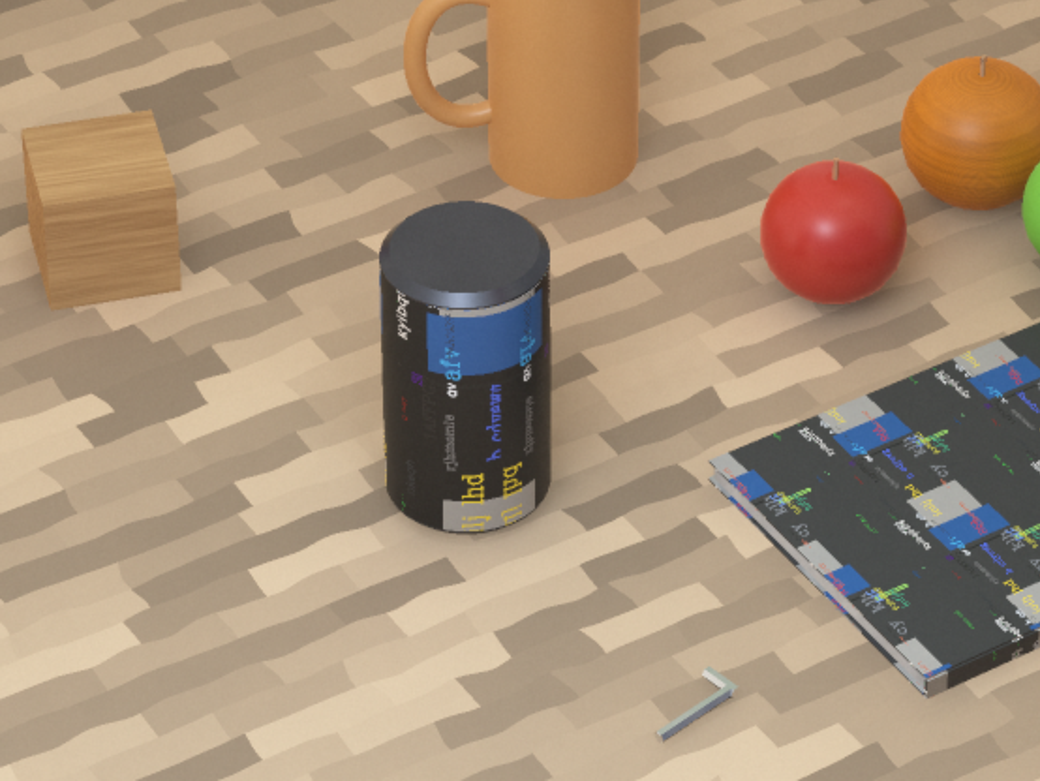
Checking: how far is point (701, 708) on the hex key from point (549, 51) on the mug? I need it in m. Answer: About 0.34 m
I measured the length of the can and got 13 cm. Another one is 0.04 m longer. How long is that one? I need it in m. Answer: 0.17 m
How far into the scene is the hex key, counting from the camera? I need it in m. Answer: About 1.86 m
